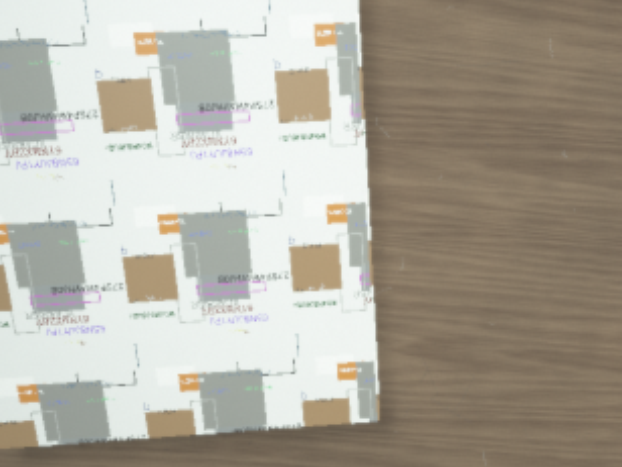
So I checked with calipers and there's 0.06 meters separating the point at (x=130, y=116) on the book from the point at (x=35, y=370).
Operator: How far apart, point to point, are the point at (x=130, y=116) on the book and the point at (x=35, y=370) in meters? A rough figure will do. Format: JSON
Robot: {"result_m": 0.06}
